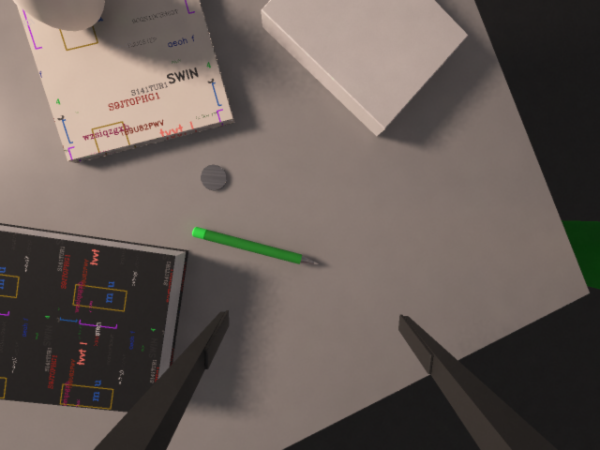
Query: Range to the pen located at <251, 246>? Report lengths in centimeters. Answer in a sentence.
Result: The camera is separated from the pen located at <251, 246> by 22 centimetres.
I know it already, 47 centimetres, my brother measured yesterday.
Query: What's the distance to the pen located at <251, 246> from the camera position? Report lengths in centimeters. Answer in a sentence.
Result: Measured from the camera, the pen located at <251, 246> is 47 centimetres away.
